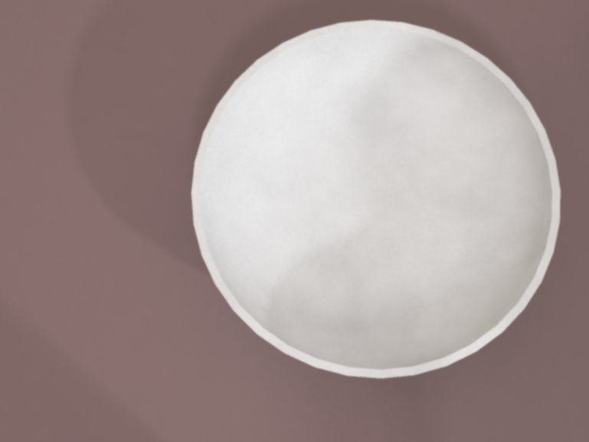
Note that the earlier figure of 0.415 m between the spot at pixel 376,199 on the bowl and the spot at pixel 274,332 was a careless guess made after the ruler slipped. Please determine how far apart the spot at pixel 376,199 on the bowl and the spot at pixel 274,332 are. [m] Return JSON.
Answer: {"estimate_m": 0.074}
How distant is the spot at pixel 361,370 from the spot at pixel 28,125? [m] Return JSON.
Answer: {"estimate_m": 0.174}
